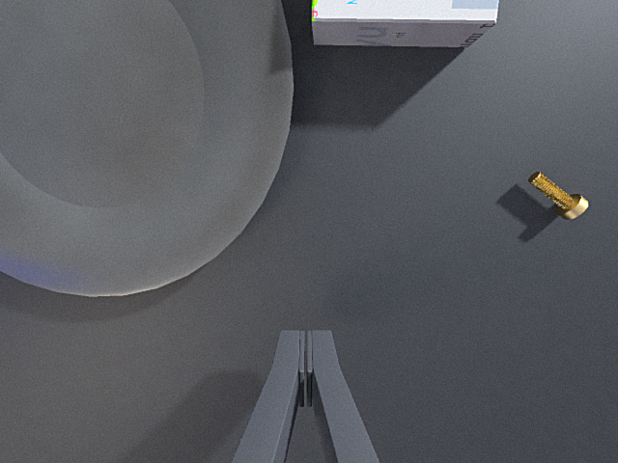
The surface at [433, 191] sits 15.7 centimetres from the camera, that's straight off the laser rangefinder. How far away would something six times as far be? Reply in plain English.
It works out to 94.2 centimetres.
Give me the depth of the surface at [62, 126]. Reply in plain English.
15.6 centimetres.
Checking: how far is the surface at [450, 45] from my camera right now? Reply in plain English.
The depth is 14.3 centimetres.
